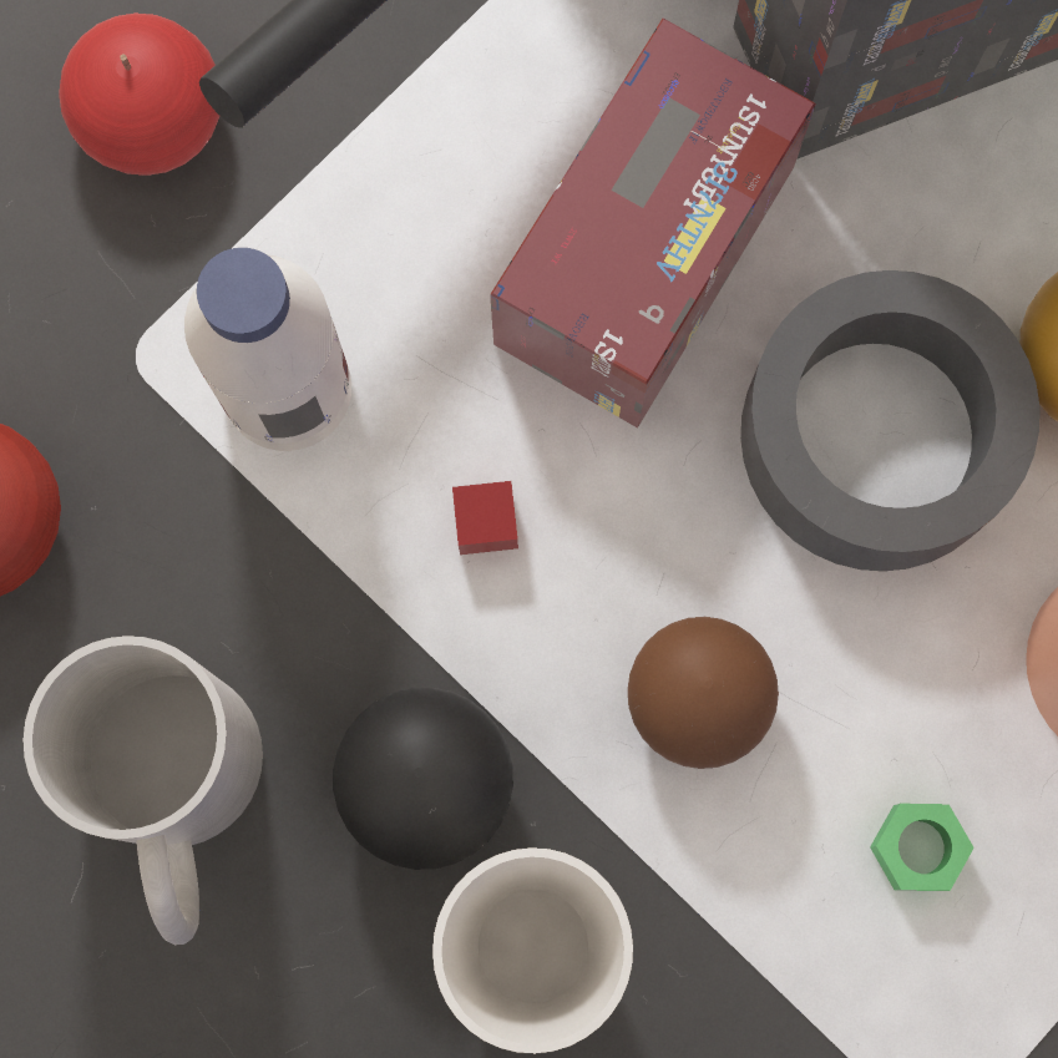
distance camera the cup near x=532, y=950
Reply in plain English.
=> The depth of the cup near x=532, y=950 is 840 mm.
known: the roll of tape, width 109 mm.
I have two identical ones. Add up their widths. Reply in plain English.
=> Going by the figure you gave, it's 218 mm.
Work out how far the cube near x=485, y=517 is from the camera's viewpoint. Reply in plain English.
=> Relative to the camera, the cube near x=485, y=517 sits at a depth of 858 mm.
